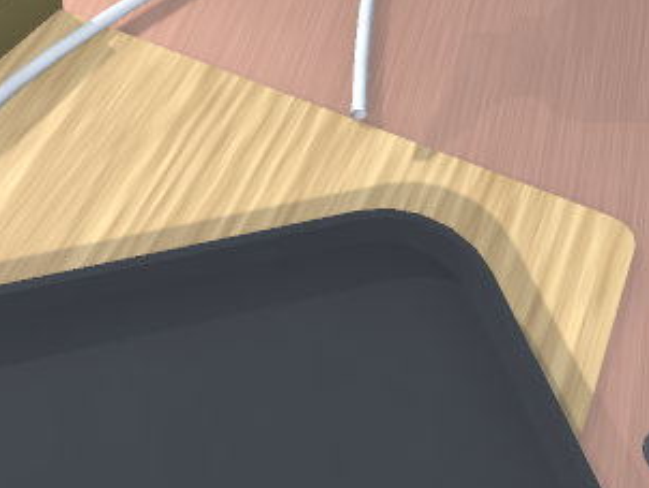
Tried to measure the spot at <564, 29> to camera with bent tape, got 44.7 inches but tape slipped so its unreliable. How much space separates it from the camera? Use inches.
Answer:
17.5
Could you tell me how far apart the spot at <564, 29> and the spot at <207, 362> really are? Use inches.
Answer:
9.1
